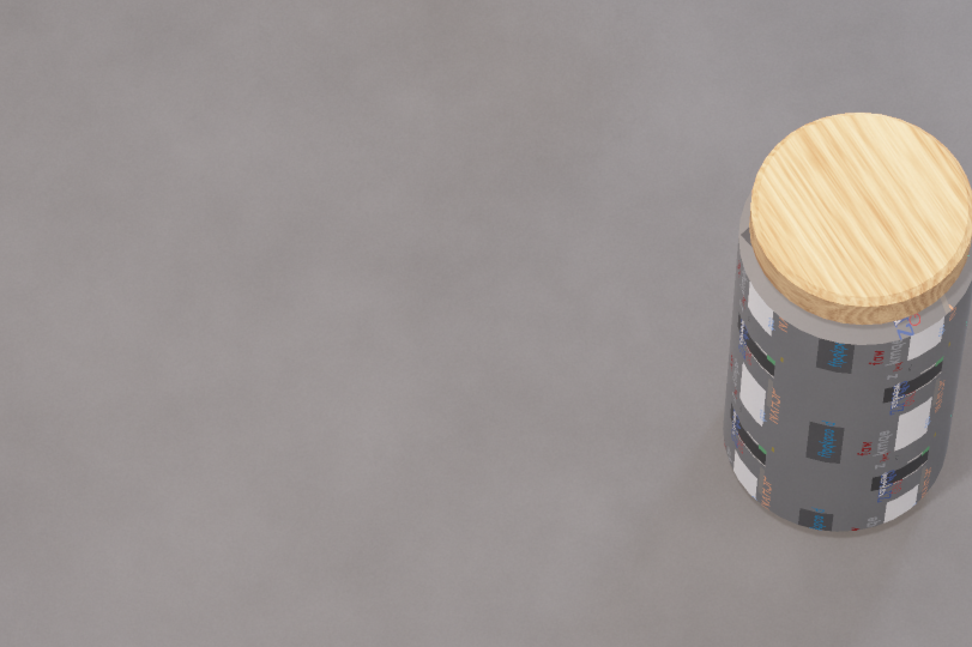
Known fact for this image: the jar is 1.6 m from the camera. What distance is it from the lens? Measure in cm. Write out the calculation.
Distance = 160.0 cm (your figure)
Answer: 160.0 cm
